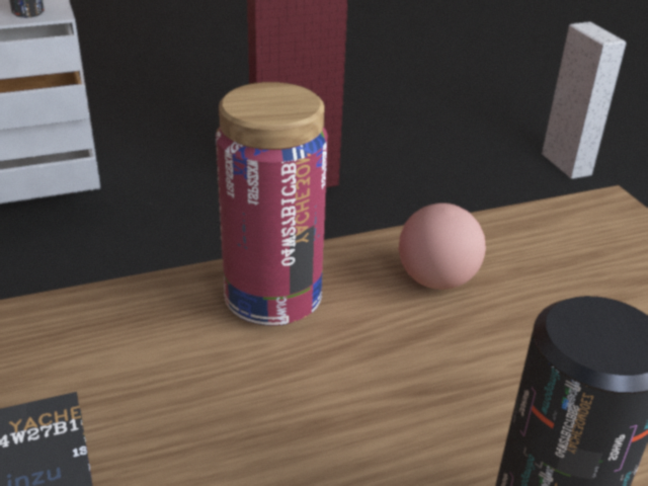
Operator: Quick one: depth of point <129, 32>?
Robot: ~3307 mm.
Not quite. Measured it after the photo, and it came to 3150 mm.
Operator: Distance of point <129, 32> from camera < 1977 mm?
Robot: No.
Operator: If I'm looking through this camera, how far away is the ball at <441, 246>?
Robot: ~475 mm.
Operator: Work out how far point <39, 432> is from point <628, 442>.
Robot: ~268 mm.
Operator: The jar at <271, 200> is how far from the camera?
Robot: ~419 mm.
